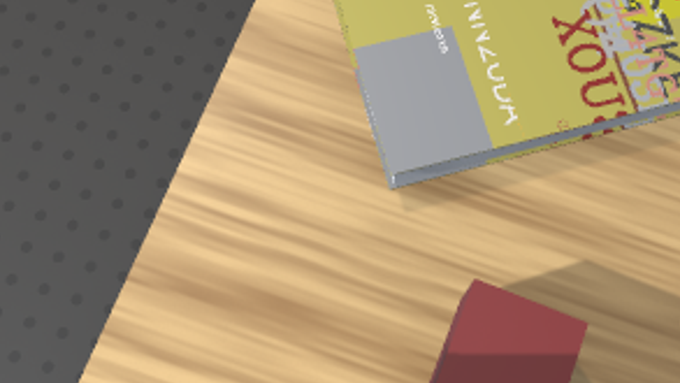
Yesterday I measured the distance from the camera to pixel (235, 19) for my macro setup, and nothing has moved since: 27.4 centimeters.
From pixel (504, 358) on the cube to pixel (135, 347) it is 11.2 centimeters.
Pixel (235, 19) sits 27.4 centimeters from the camera.
